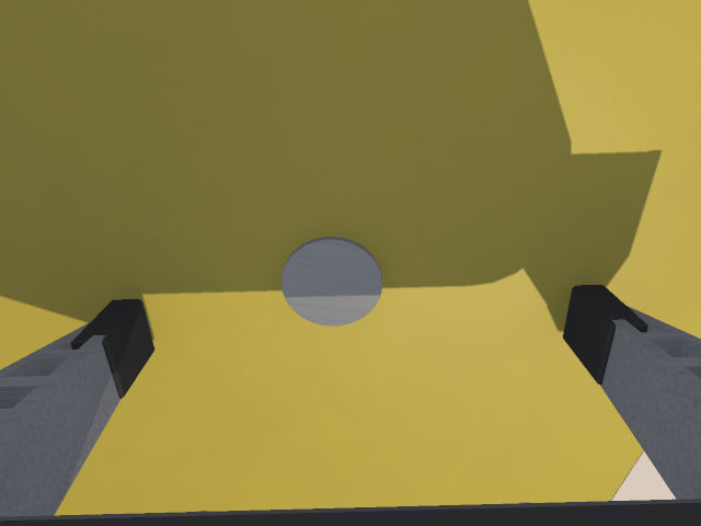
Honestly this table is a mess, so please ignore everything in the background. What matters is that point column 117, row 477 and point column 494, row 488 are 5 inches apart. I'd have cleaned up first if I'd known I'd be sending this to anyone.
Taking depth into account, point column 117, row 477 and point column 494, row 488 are 5 inches apart.
